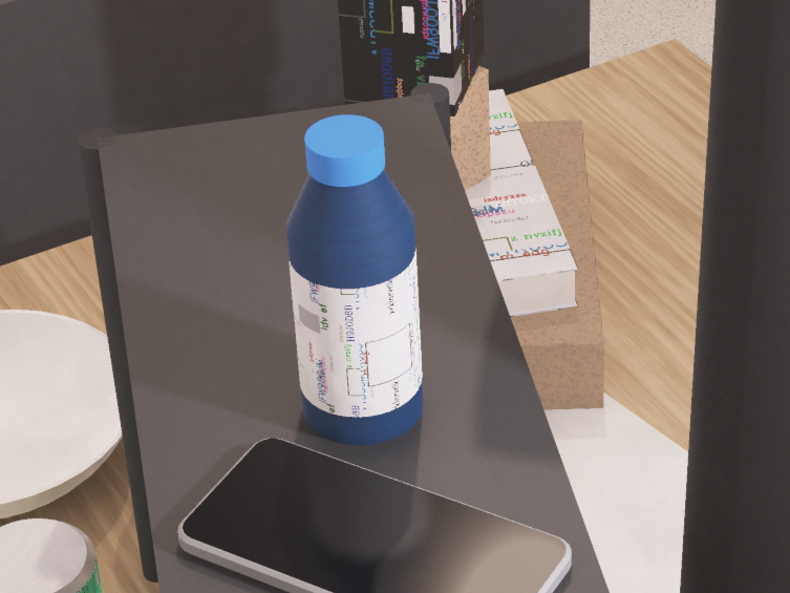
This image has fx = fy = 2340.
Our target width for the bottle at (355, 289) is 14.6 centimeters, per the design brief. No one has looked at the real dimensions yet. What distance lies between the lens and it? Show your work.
Physical span ≈ 4.9 cm
Edges: (291, 284), (416, 275)
Apparent span = √((416 − 291)² + (284 − 275)²) = 125 px
Distance from the camera = focal length × physical span ÷ apparent span = 2340 × 4.9 ÷ 125 = 91.7 cm
